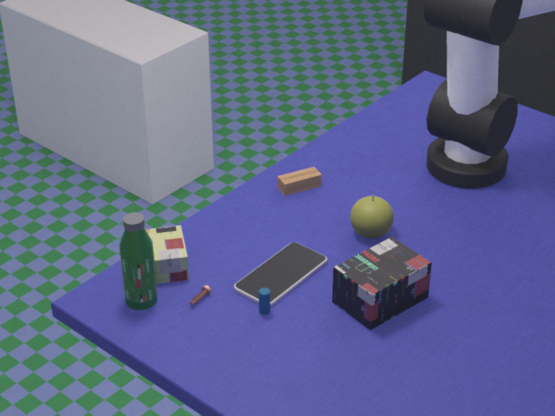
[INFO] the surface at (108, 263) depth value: 301 centimetres
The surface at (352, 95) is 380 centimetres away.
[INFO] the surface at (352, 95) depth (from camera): 380 centimetres
